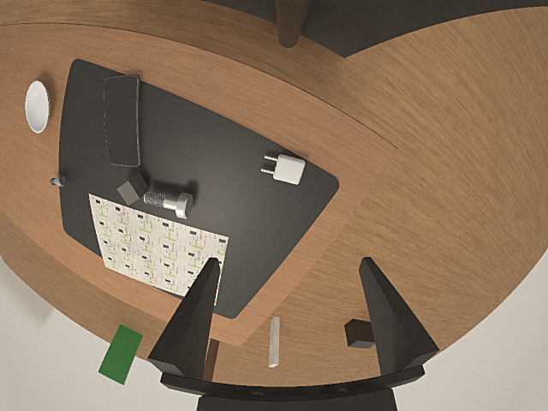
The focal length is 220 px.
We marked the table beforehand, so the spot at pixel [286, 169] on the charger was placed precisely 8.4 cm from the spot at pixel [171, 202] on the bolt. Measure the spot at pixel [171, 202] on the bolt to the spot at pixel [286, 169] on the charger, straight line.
8.4 cm.
